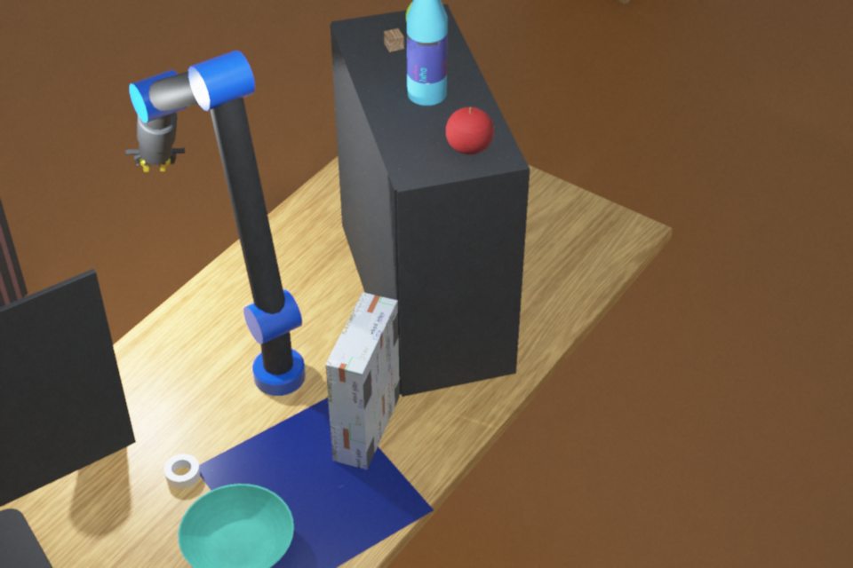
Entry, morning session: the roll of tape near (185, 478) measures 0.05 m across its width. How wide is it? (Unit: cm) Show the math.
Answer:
True size = 5.0 cm (from the question)
No estimate is needed, so the answer is 5.0 cm.
